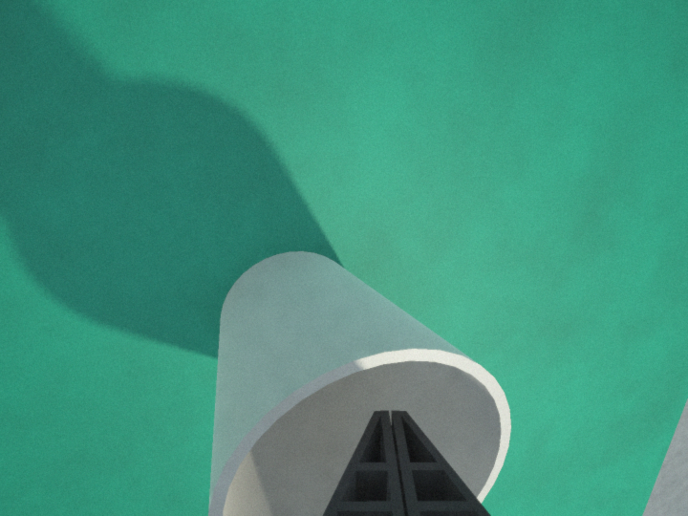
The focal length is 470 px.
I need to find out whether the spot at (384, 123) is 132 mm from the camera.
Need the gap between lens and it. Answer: The camera is 165 mm from the spot at (384, 123).
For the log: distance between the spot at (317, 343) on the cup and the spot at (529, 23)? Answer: My estimate is 141 mm.
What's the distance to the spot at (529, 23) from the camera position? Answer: Estimated at 169 mm.
